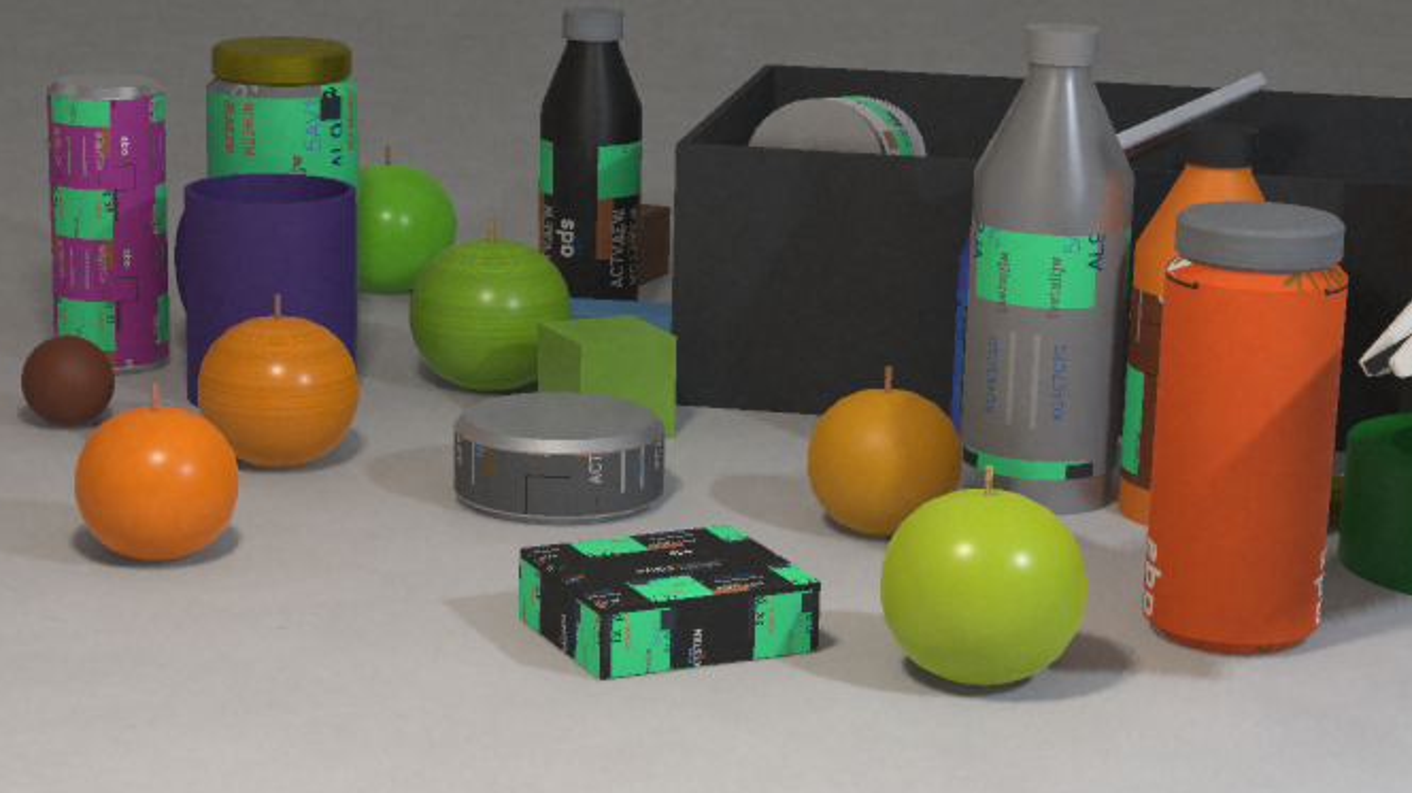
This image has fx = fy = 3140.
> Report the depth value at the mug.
53.9 inches
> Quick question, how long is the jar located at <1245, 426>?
6.2 inches
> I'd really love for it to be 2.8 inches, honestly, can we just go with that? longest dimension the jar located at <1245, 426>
6.2 inches
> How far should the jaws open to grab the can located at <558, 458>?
3.2 inches
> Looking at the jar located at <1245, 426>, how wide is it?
2.4 inches
